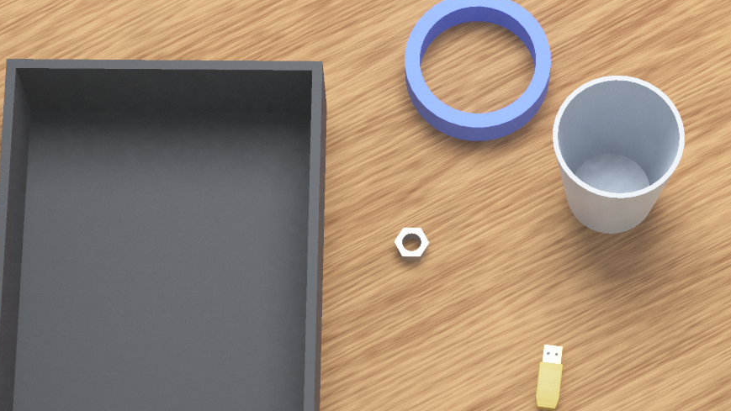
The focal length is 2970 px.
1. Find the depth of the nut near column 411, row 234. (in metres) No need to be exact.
The camera sees the nut near column 411, row 234 at a depth of 1.9 metres.
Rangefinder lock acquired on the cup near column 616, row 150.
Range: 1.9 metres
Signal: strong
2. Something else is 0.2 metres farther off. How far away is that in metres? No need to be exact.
That would be 2.1 metres.
